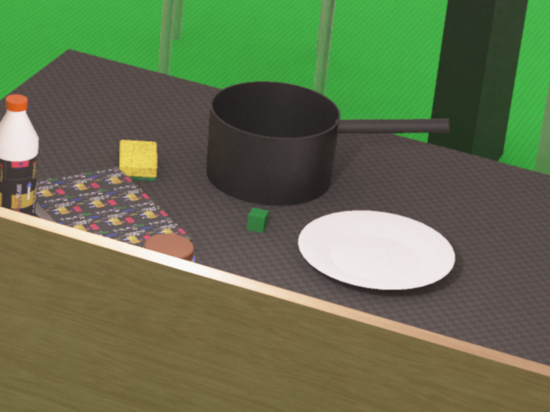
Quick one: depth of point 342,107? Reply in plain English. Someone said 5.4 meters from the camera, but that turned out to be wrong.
The z-distance from the camera to point 342,107 is 5.13 meters.
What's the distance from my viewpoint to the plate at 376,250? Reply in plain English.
Measured from the camera, the plate at 376,250 is 3.04 meters away.
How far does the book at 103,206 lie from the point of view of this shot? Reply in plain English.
The book at 103,206 sits 3.04 meters from the camera.
